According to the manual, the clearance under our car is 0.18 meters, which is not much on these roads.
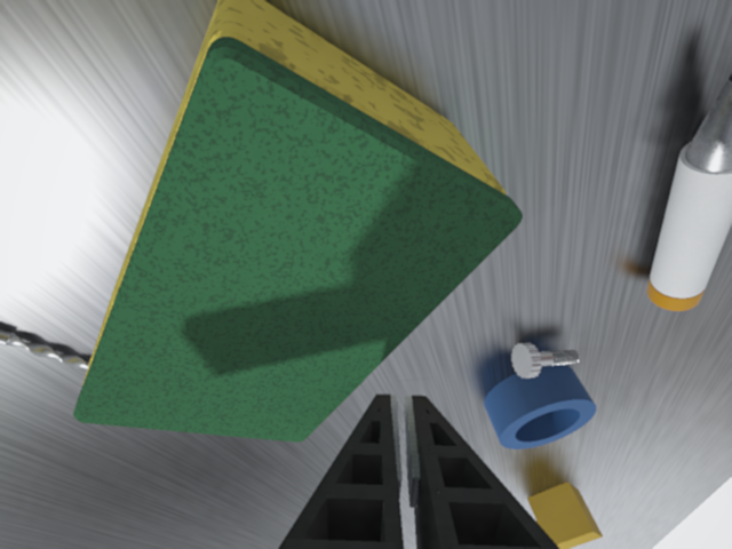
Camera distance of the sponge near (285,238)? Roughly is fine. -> about 0.07 meters
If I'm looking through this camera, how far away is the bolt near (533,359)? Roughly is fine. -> about 0.17 meters
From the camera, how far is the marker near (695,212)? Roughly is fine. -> about 0.12 meters
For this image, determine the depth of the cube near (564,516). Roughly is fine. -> about 0.33 meters
